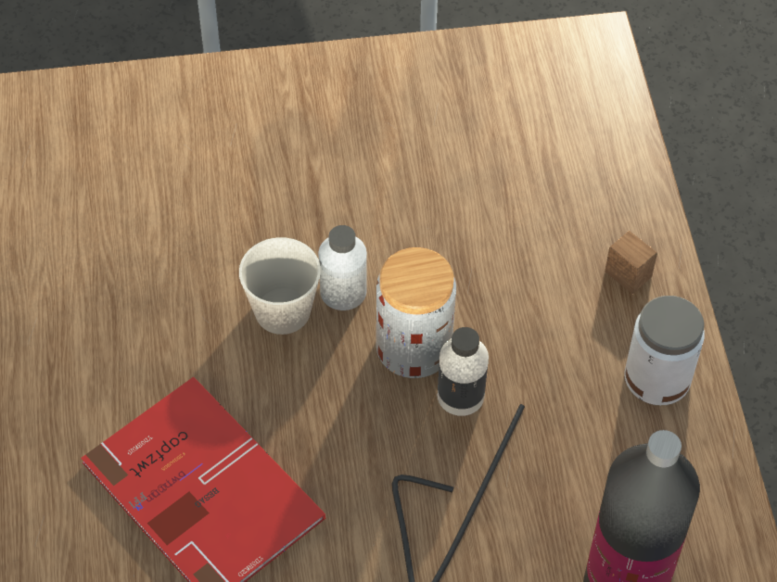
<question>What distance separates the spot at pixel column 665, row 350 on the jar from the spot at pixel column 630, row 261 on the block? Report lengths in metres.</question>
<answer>0.17</answer>
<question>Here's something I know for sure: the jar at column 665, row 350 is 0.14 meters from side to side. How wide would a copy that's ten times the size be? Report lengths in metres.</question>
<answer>1.4</answer>
